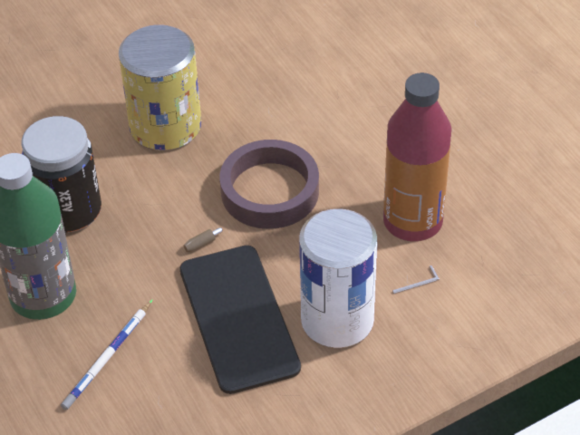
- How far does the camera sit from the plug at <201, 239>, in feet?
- about 4.5 feet
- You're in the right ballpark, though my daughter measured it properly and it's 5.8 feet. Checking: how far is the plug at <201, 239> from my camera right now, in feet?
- 5.8 feet
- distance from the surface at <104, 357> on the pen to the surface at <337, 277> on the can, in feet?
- about 1 foot
